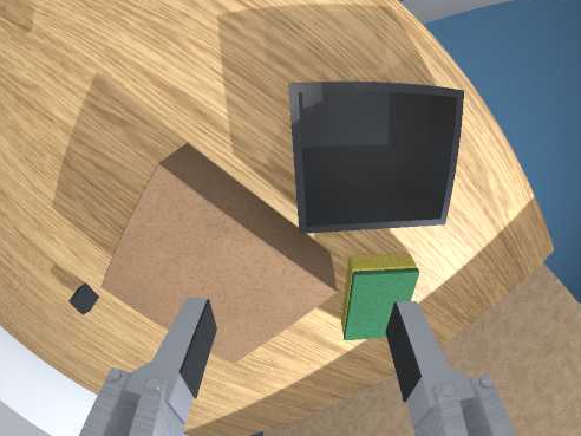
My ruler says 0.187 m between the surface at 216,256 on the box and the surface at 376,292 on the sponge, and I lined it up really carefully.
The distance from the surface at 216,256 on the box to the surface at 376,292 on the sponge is 0.187 m.
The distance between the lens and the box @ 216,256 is 0.244 m.
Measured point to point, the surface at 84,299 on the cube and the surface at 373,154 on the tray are 0.476 m apart.
